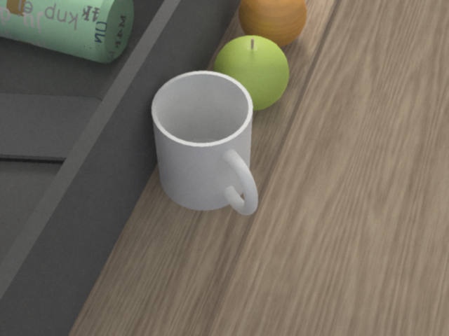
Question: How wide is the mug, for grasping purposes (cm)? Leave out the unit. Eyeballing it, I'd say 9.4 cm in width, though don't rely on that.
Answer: 7.1

